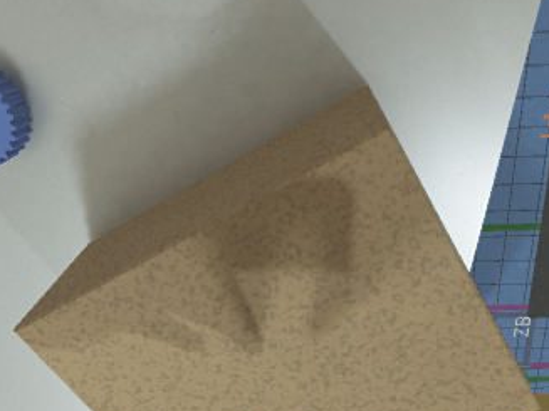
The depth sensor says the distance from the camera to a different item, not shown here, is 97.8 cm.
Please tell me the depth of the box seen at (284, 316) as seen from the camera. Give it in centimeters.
It's about 13.3 cm away.

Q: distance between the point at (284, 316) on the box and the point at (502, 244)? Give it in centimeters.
It comes to 9.2 cm.

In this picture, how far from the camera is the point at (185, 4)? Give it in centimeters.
Maybe 15.2 cm.

